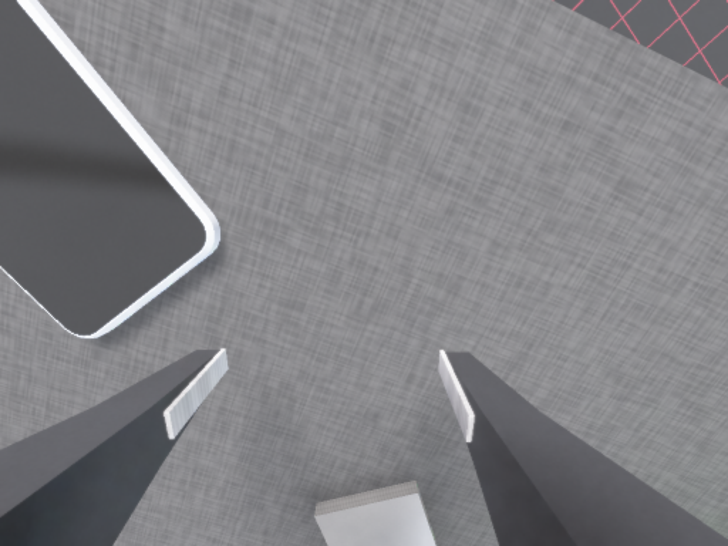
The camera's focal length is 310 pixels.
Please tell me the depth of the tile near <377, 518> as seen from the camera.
0.147 metres.
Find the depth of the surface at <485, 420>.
0.058 metres.
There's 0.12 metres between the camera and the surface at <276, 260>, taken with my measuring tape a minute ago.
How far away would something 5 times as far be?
0.6 metres.
